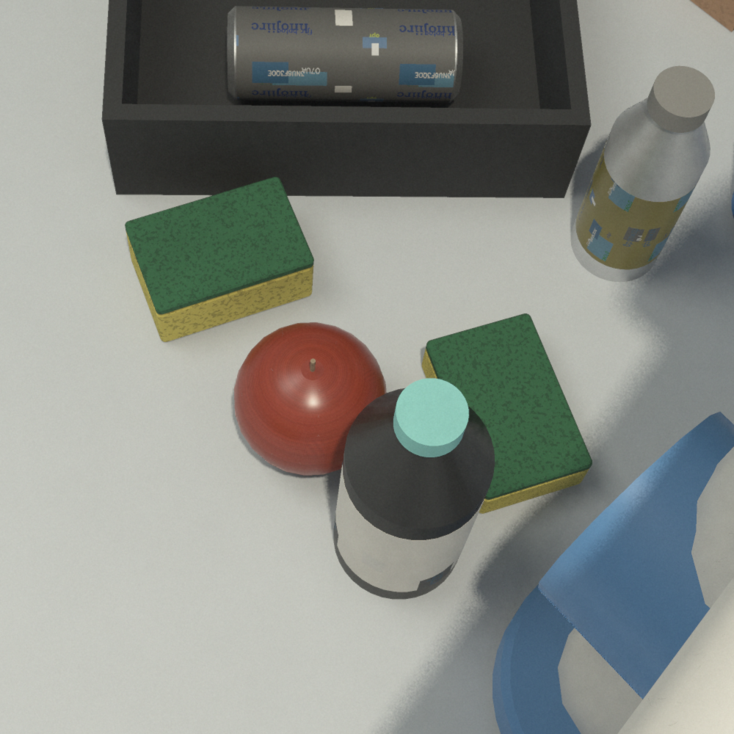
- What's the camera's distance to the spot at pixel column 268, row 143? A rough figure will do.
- Maybe 0.75 m.
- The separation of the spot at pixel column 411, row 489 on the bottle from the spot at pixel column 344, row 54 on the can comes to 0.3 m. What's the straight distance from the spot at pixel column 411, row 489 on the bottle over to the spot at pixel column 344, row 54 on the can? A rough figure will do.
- 0.3 m, as you mentioned.
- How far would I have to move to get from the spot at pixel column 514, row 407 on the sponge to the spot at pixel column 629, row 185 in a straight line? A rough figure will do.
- It comes to 0.13 m.
